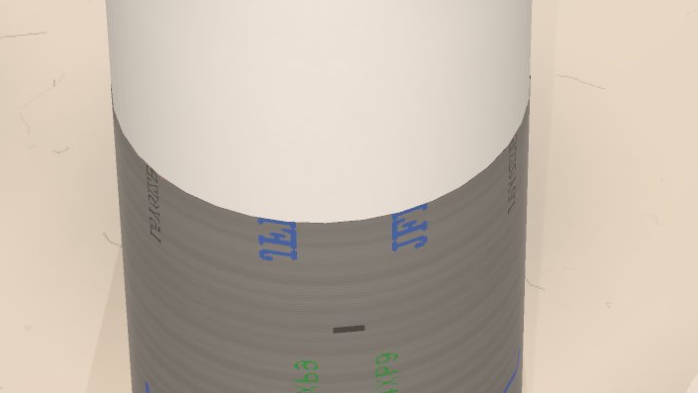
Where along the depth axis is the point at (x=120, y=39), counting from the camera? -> 27 inches
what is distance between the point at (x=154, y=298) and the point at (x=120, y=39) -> 2 inches
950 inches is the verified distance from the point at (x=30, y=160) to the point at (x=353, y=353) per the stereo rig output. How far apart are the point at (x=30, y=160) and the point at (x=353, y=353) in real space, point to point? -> 950 inches can't be right. It looks like about 9 inches.
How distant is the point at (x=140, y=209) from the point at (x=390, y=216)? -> 2 inches
